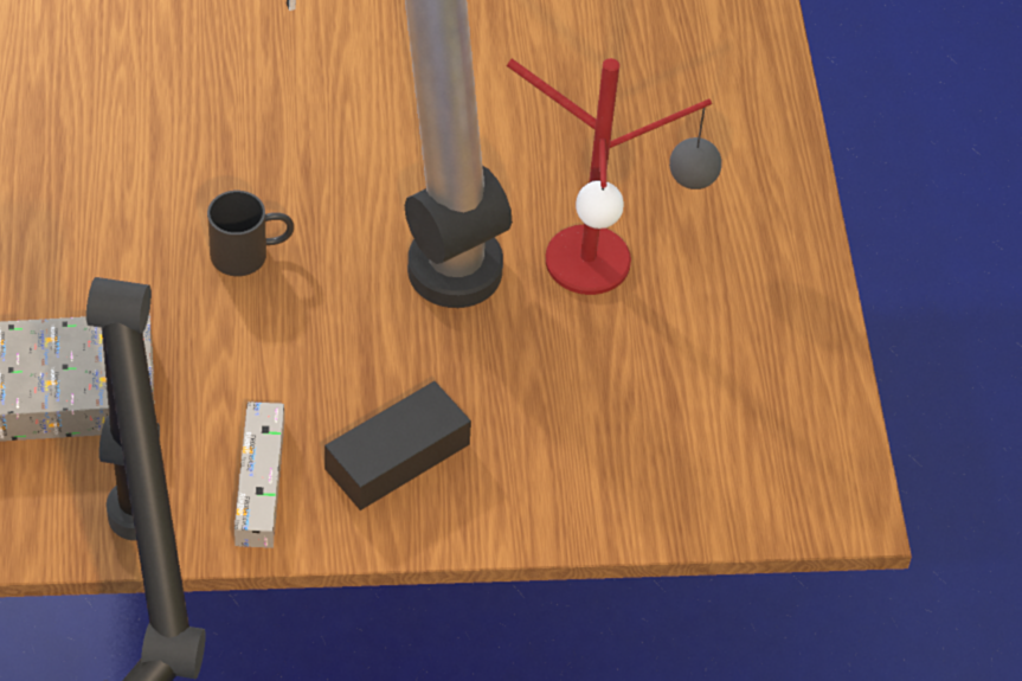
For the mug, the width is 10 cm.
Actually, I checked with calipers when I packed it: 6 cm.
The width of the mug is 6 cm.
